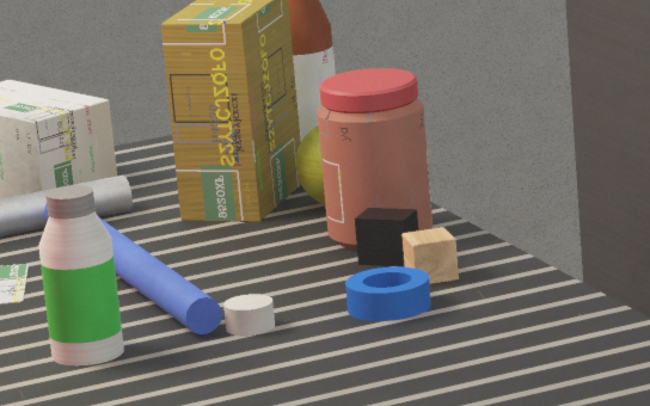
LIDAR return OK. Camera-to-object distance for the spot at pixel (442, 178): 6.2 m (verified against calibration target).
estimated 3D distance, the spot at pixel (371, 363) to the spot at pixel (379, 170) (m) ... 0.32
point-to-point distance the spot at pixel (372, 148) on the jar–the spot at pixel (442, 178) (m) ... 3.26
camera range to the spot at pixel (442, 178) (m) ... 6.2
